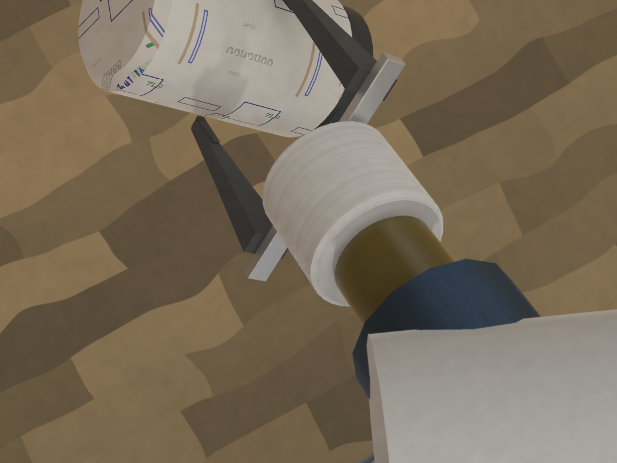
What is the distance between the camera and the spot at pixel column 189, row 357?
About 155.9 centimetres from the camera.
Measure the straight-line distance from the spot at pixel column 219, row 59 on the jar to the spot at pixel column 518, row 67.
That's roughly 93.9 centimetres.
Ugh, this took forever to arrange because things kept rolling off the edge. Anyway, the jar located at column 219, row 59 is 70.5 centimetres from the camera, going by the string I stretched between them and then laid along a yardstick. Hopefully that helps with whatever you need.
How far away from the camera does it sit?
It's 70.5 centimetres away.
